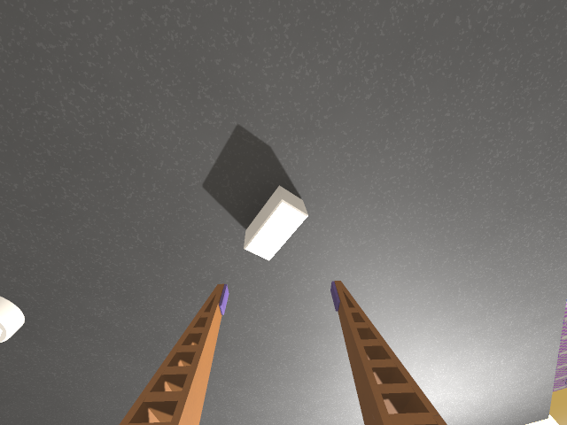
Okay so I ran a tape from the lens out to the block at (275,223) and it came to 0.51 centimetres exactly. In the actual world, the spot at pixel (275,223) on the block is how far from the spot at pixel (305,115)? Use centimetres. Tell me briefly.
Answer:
I get 10.4 centimetres.
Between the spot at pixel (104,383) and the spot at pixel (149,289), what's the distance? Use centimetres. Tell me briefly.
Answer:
Straight line: 27.5 centimetres.
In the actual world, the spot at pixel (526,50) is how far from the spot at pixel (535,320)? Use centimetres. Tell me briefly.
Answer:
About 49.5 centimetres.
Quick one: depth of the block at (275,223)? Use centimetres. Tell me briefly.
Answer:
0.51 centimetres can't be right. It looks like about 20.7 centimetres.
